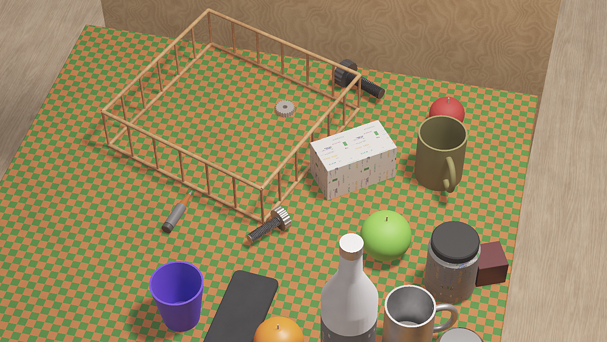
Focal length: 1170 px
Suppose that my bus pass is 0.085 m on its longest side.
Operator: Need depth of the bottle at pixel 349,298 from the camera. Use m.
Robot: 1.5 m
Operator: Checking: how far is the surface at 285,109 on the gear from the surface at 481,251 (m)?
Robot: 0.45 m
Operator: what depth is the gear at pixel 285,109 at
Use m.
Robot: 2.01 m
